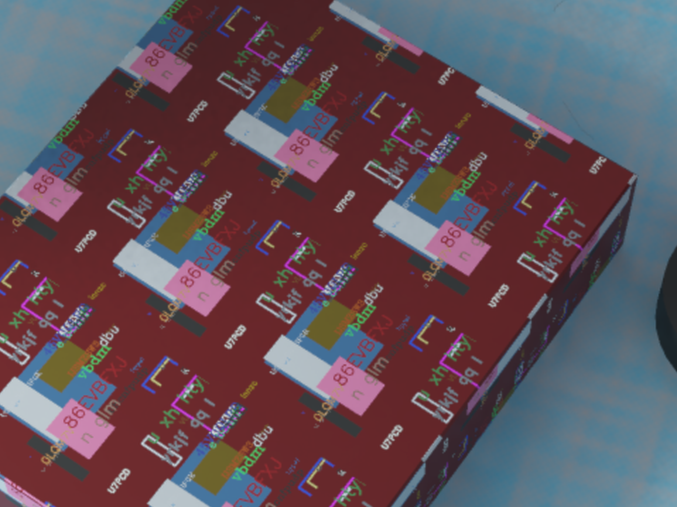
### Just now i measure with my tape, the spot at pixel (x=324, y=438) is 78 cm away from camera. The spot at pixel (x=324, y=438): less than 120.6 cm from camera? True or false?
True.

